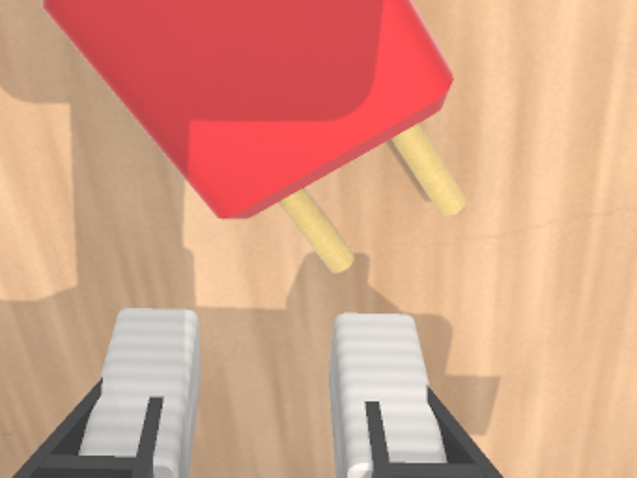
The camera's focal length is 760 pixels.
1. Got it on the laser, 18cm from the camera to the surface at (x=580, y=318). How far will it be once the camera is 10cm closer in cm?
8cm.
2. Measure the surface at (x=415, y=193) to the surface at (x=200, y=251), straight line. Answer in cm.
5cm.
